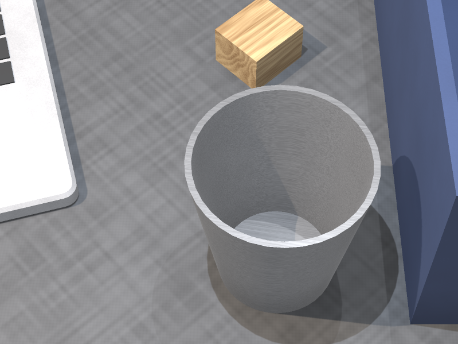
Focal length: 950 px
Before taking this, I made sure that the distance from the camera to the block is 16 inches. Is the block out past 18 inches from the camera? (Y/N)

N

